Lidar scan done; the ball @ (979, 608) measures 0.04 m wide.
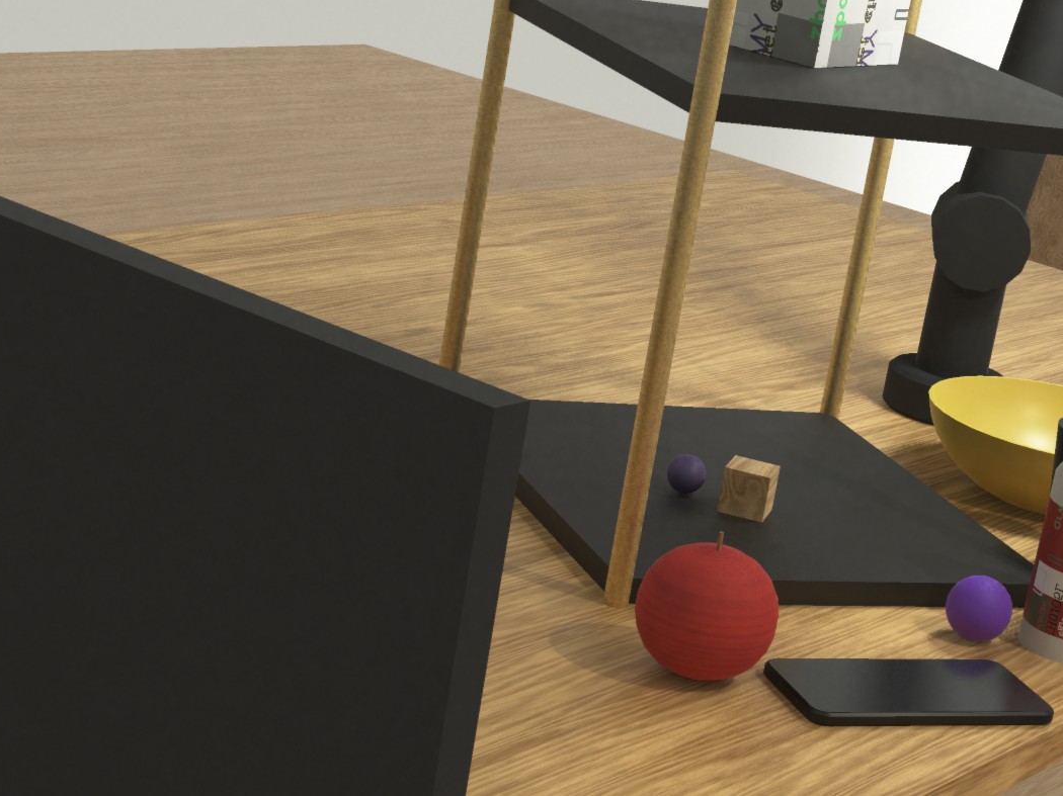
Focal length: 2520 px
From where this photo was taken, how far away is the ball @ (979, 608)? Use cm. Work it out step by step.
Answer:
Real size ≈ 4.0 cm, as given
Endpoints: (946, 608), (1011, 608)
Size in the image = 1011 - 946 = 65 px
Depth = focal length · real size / size in the image = 2520 · 4.0 / 65 = 155.1 cm
